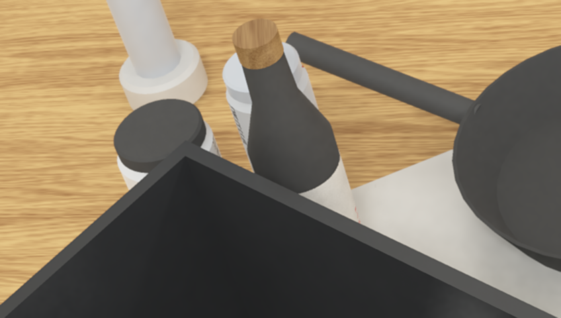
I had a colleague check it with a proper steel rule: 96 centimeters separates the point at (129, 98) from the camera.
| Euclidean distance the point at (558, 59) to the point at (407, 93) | 9 centimeters |
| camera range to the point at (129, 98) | 96 centimeters |
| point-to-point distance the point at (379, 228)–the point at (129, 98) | 22 centimeters |
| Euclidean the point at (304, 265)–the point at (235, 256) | 6 centimeters |
